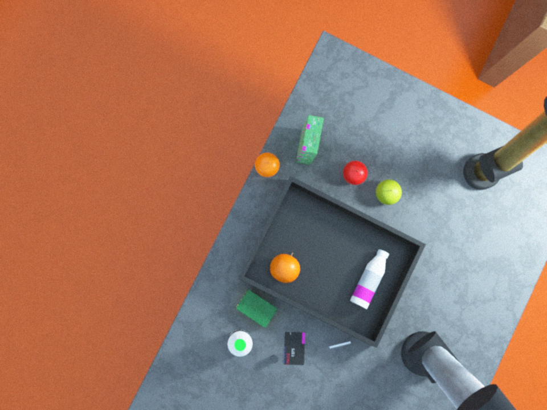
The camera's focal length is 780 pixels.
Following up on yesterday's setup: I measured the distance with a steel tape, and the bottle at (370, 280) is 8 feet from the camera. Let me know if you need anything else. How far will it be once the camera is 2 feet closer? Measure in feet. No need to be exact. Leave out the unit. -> 6
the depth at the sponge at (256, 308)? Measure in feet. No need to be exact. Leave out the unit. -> 8
